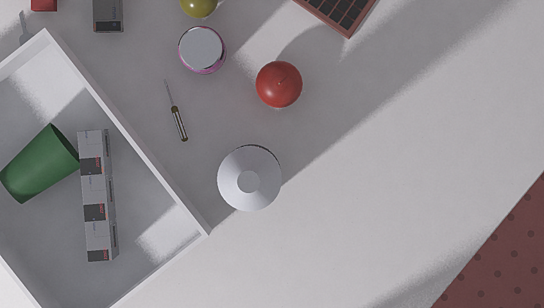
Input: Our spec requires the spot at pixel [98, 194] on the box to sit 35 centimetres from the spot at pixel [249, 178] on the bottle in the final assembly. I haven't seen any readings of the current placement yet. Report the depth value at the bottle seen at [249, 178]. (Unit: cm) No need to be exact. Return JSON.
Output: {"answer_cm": 185}
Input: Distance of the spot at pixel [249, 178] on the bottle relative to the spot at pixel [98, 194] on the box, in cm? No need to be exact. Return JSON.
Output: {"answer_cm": 31}
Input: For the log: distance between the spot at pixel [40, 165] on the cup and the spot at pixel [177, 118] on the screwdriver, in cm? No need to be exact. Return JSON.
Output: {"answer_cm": 22}
